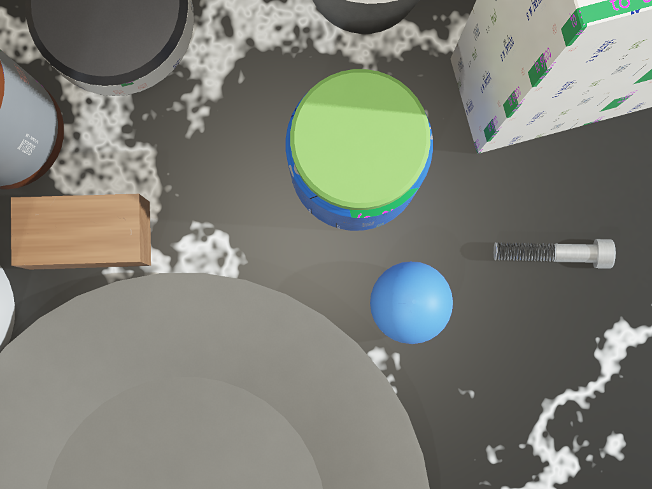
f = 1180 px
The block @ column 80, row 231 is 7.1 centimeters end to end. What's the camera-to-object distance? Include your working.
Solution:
Actual span ~ 7.1 cm (your figure)
Endpoints: (11, 233), (150, 229)
Apparent span = sqrt((150 - 11)**2 + (233 - 229)**2) = 139 px
Depth = focal length * actual span / apparent span = 1180 * 7.1 / 139 = 60.3 cm
